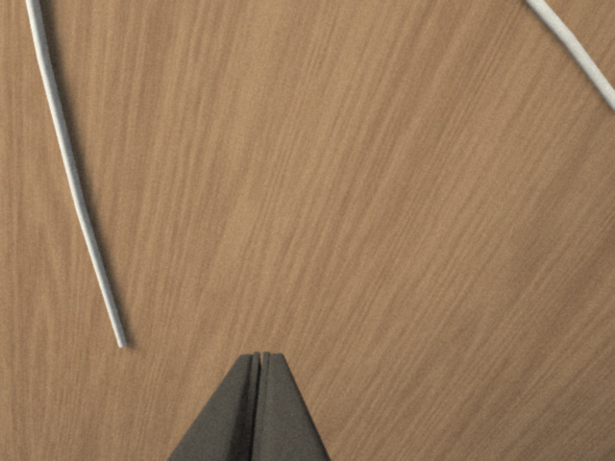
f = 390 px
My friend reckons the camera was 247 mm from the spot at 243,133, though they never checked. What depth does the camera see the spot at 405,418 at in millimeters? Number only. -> 268
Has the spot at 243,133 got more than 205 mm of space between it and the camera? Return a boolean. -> false
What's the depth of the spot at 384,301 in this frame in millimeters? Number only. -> 221
